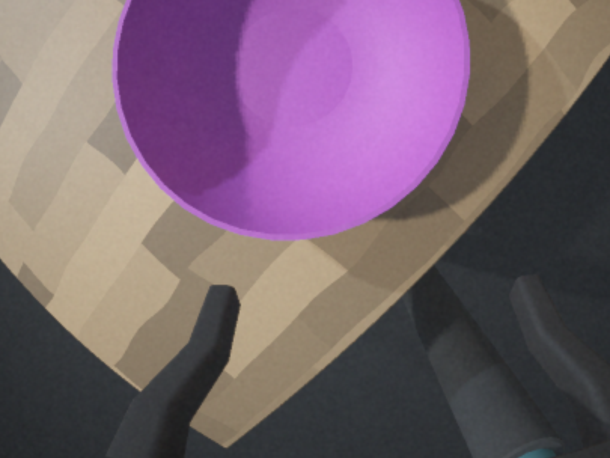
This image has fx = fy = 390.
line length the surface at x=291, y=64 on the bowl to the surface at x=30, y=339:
167.2 cm.
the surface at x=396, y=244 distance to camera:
24.9 cm.
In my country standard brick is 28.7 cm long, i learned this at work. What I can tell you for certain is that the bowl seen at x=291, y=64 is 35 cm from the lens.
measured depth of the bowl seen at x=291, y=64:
35 cm.
